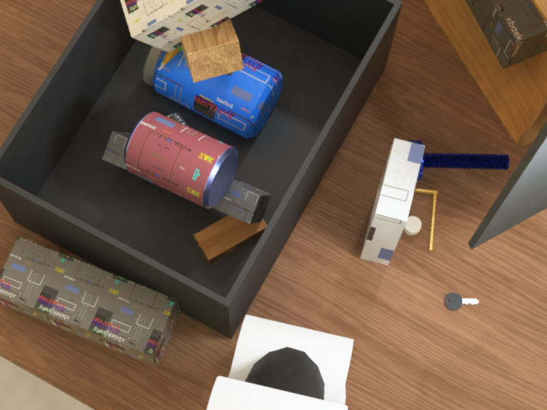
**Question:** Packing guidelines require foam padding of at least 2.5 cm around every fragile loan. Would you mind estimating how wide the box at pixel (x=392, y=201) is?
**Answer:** Approx. 4 cm

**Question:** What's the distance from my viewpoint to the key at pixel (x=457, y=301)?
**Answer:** Approx. 136 cm

